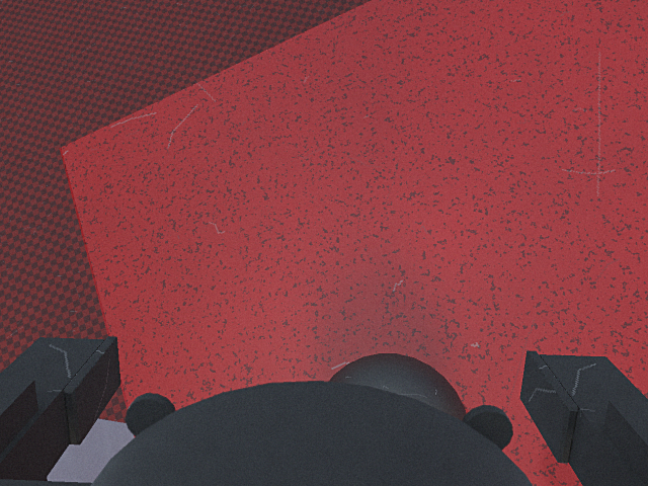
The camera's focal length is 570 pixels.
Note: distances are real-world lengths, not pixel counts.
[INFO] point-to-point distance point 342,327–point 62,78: 1204 millimeters
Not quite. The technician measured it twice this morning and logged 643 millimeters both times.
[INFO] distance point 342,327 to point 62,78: 643 millimeters
